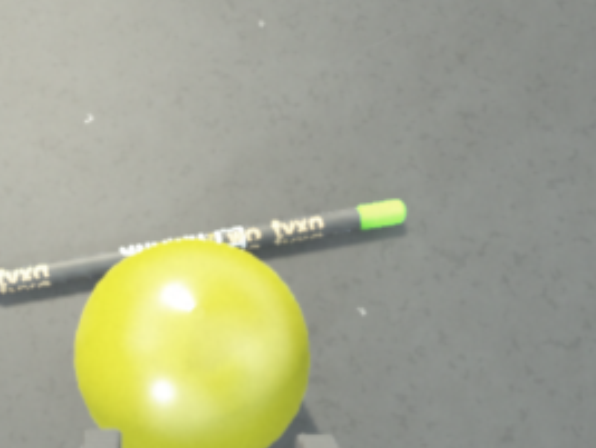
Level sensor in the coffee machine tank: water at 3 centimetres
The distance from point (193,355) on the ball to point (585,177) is 16.4 centimetres.
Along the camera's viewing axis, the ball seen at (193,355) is 12.2 centimetres out.
